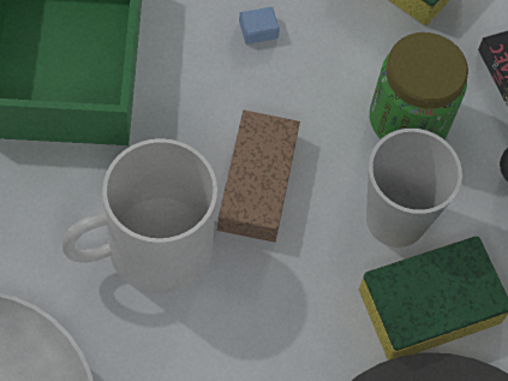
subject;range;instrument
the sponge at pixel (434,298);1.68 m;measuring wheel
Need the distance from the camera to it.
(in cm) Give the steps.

Depth ≈ 168.0 cm, as given
No estimate is needed, so the answer is 168.0 cm.
